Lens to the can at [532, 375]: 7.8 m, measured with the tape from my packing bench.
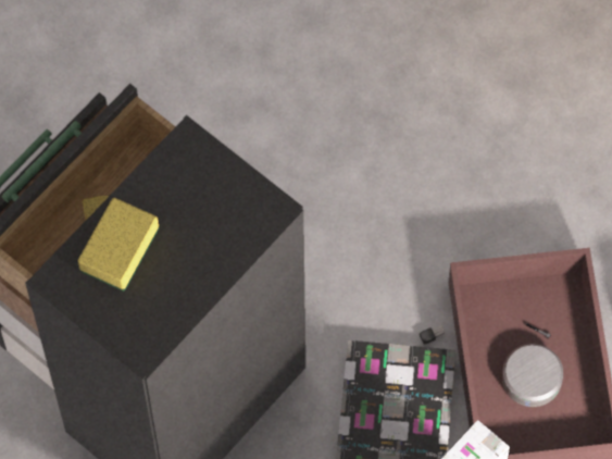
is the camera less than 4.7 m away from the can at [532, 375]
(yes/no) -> no
